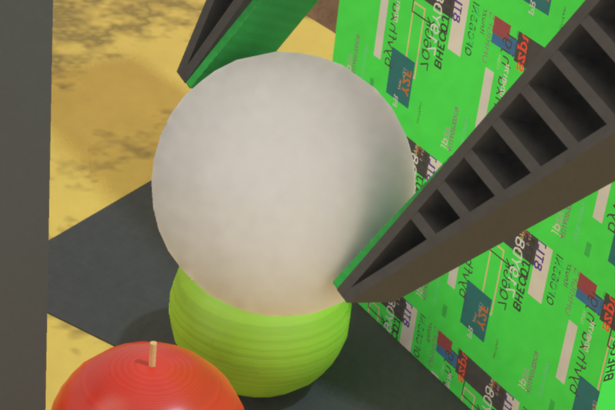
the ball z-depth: 31.8cm
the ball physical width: 4.8cm
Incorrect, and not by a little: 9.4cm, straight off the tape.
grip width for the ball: 9.4cm
